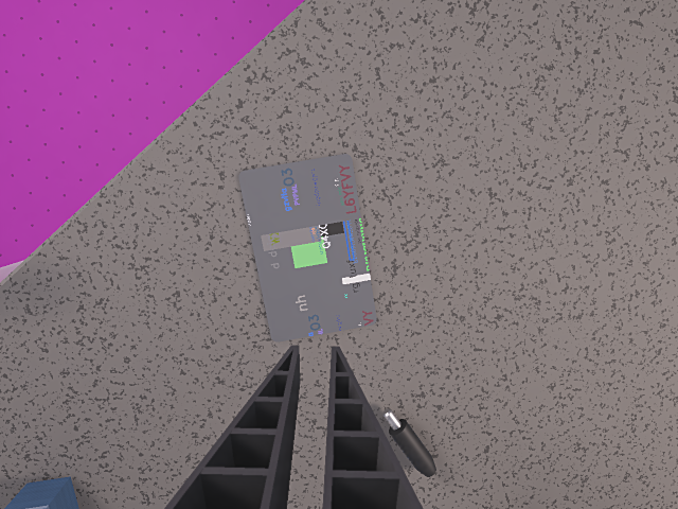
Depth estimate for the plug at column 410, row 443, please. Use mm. Approximately 232 mm.
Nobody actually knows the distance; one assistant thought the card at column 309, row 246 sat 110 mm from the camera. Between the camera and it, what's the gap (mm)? Approximately 220 mm.
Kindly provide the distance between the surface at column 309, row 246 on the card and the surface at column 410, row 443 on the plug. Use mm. Approximately 114 mm.
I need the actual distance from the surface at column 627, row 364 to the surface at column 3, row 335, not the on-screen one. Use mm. Approximately 320 mm.
